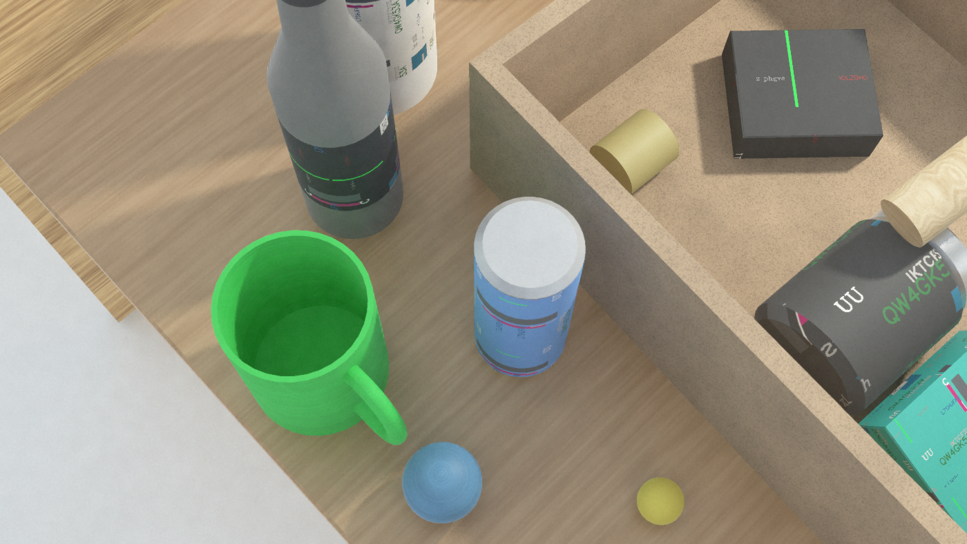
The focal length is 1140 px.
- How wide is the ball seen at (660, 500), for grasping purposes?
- Approximately 24mm.
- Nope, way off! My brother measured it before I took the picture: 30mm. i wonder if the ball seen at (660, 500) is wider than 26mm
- Yes
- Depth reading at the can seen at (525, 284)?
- It's 657mm away.
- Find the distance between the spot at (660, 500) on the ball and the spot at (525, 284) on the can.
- It comes to 192mm.
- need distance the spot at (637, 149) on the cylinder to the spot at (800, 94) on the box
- Straight line: 138mm.
